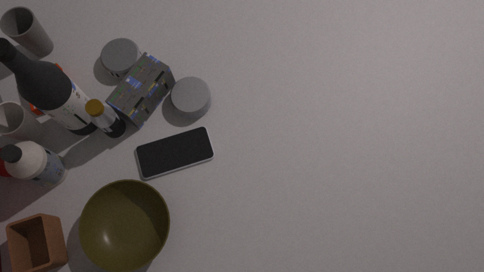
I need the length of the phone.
15.2 centimeters.
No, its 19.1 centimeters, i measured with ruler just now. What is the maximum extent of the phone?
19.1 centimeters.
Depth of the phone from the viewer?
102.1 centimeters.
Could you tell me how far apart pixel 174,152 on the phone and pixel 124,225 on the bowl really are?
21.6 centimeters.
